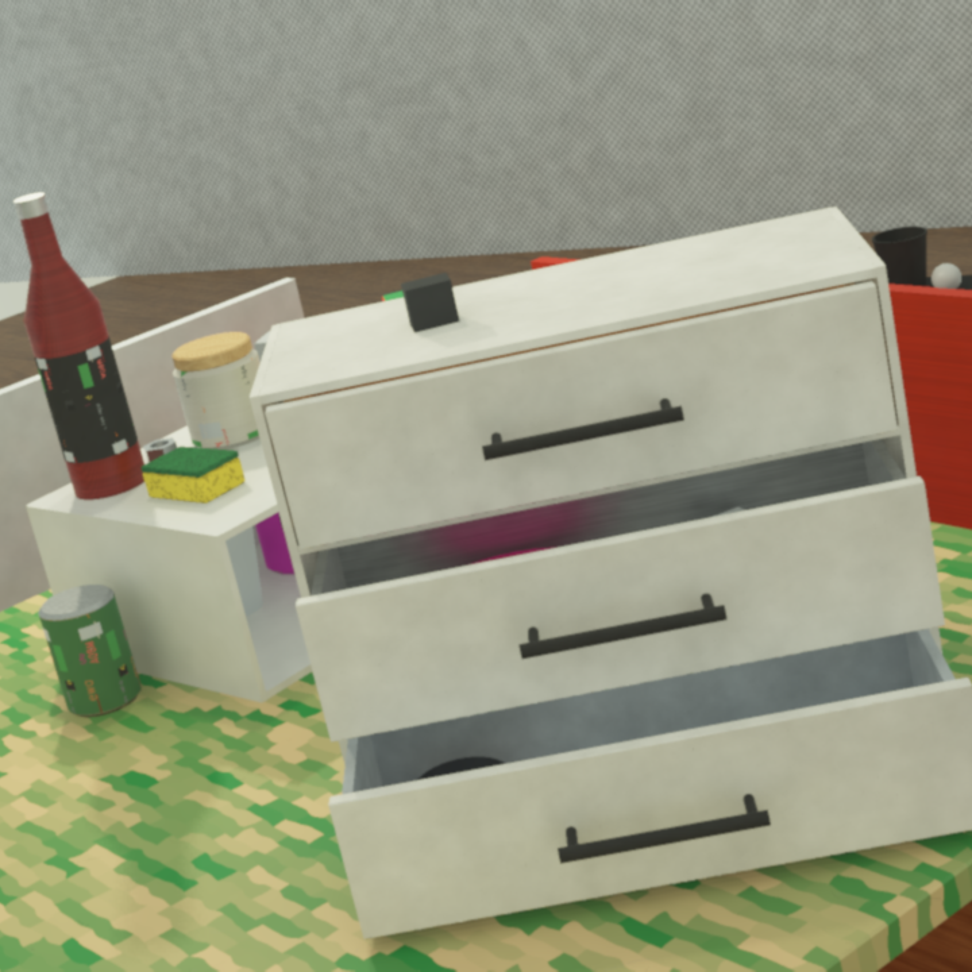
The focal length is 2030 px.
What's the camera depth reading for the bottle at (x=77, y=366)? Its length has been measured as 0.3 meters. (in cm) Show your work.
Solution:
True span ≈ 30.0 cm, as given
Endpoints: (28, 196), (114, 495)
Span in pixels = √((114 − 28)² + (495 − 196)²) = 311 px
Depth = focal length × true span / span in pixels = 2030 × 30.0 / 311 = 195.8 cm
